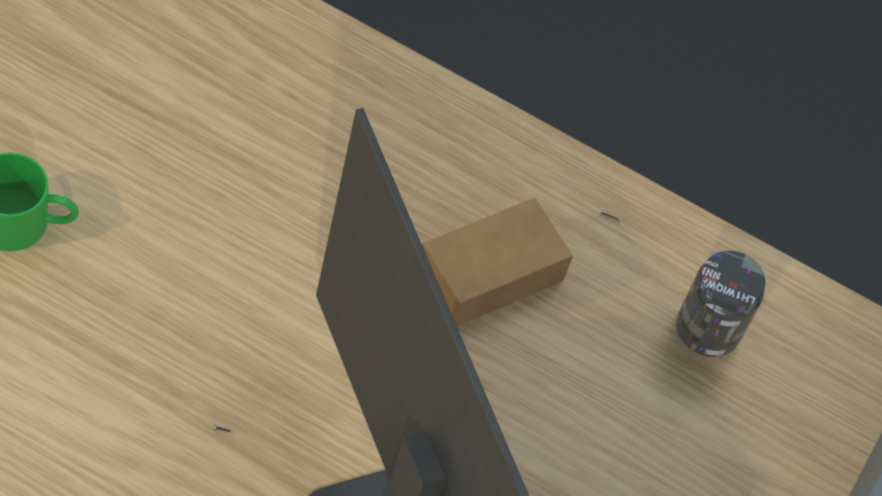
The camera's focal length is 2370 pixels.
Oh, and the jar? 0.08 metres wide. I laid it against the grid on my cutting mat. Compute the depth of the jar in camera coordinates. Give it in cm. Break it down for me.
Real size: about 8.0 cm (as stated)
Opposite edges: (689, 287), (751, 318)
Size in the image = sqrt((751 - 689)^2 + (318 - 287)^2) = 69 px
Distance = focal length * real size / size in the image = 2370 * 8.0 / 69 = 274.8 cm
